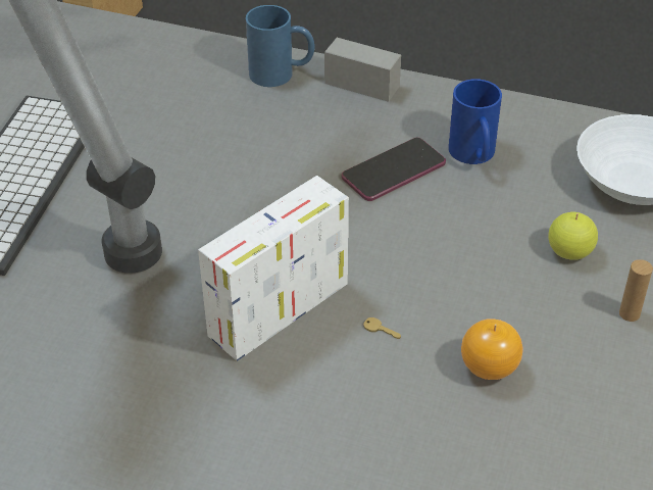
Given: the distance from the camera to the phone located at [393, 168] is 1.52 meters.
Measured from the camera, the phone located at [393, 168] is 1.52 meters away.
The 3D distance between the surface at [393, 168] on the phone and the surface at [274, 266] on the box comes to 0.32 meters.
